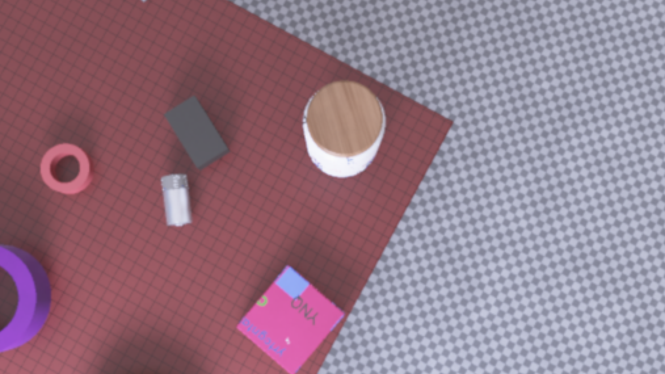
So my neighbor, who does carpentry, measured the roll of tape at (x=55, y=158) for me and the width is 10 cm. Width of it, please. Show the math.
Real size ≈ 10.0 cm (given)
There's nothing to calculate: the width is 10.0 cm.
